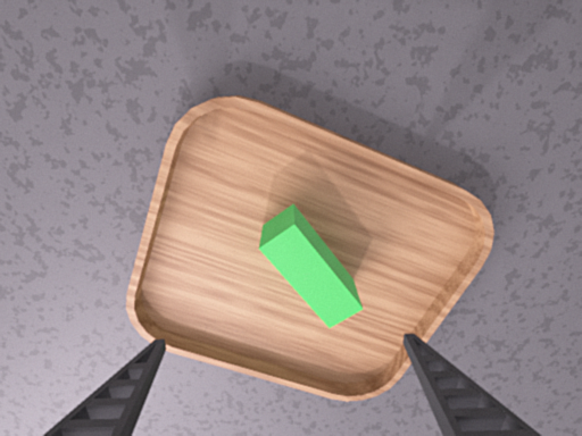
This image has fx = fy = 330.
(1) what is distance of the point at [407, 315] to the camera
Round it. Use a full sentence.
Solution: The camera is separated from the point at [407, 315] by 22 cm.
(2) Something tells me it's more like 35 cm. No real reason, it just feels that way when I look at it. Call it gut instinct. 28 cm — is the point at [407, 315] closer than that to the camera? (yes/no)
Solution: yes
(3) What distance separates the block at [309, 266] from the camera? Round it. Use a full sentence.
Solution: Measured from the camera, the block at [309, 266] is 17 cm away.
